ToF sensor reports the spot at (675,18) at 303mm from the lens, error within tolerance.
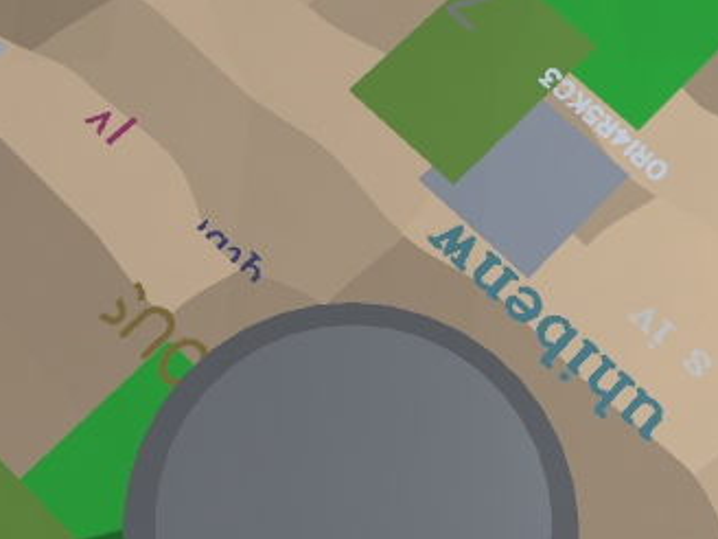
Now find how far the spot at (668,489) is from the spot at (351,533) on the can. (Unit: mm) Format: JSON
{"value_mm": 145}
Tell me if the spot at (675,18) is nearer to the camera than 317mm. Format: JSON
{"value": true}
